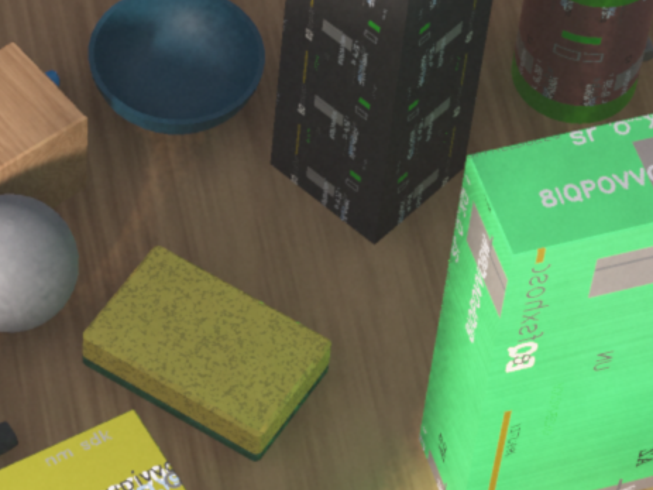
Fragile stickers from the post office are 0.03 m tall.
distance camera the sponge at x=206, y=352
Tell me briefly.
The sponge at x=206, y=352 has a depth from the camera of 1.63 m.
